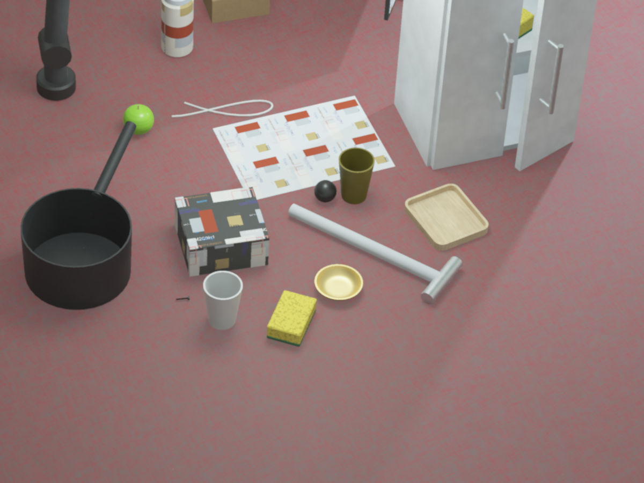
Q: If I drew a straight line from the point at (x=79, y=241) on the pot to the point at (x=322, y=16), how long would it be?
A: 2.6 feet
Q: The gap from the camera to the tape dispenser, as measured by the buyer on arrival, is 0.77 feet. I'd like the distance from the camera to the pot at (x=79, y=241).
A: 15.3 feet
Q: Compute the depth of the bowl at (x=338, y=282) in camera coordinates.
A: 15.1 feet
